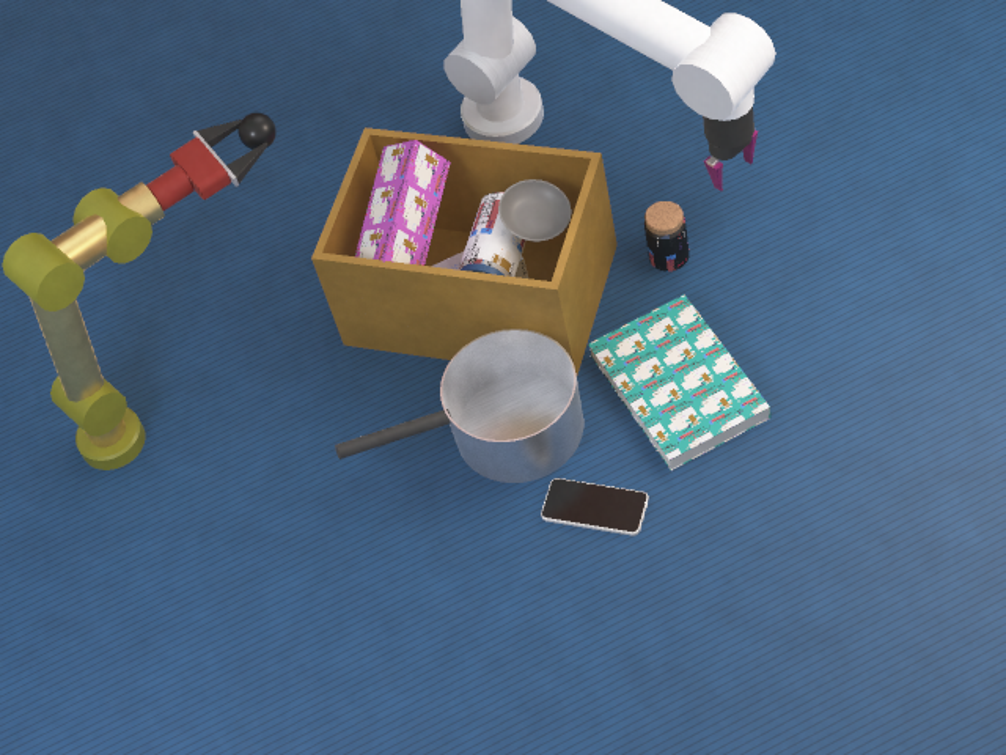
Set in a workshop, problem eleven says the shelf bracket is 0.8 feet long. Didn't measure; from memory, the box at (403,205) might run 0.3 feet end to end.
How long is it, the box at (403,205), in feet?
0.6 feet

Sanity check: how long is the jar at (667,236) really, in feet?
0.4 feet

